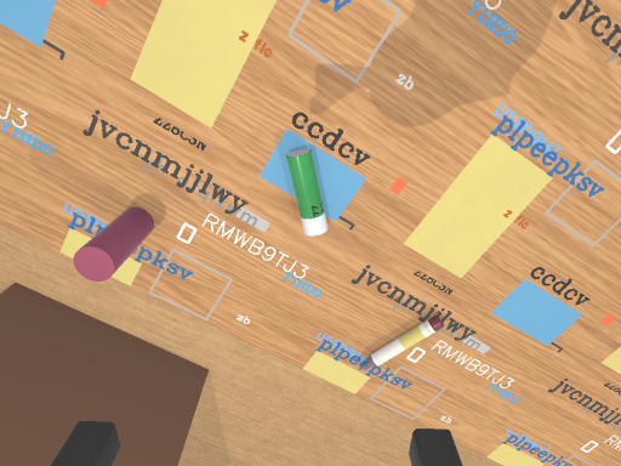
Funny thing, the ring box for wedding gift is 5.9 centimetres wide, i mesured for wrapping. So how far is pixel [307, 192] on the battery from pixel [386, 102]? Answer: 9.3 centimetres
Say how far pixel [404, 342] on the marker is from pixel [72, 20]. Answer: 39 centimetres
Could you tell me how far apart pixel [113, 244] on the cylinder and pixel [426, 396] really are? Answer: 35.7 centimetres
